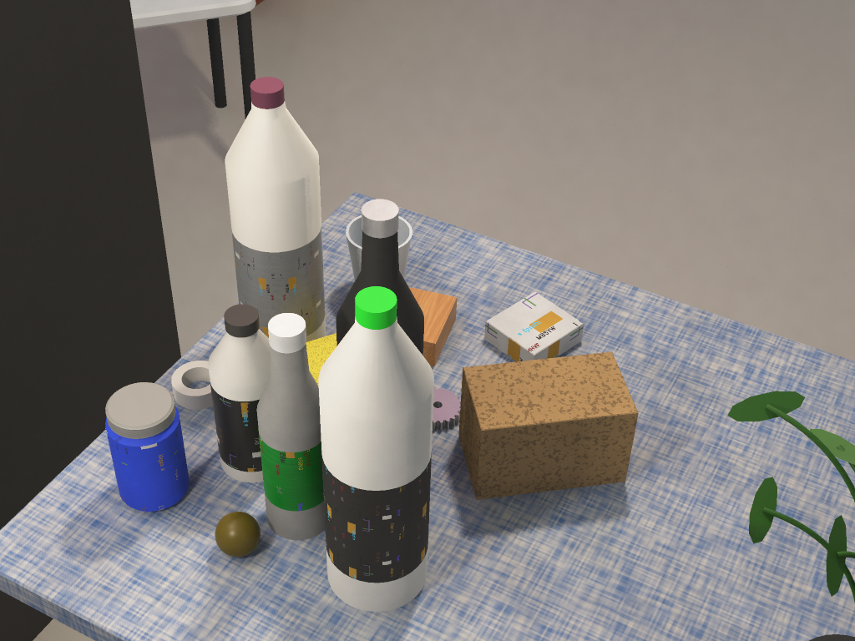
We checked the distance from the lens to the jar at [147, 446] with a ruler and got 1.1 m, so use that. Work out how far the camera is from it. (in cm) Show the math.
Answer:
Depth ≈ 110.0 cm (given)
So the depth is 110.0 cm.
